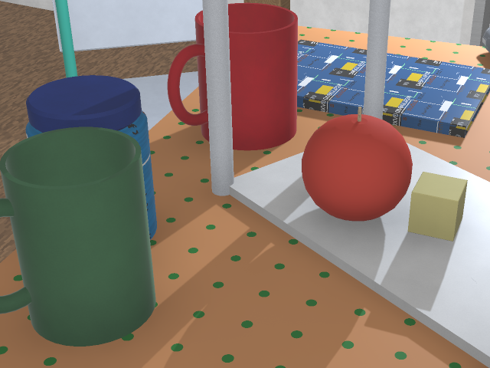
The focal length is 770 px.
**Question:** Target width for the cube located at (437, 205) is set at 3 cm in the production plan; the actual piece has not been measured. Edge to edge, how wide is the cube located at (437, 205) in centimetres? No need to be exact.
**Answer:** 4

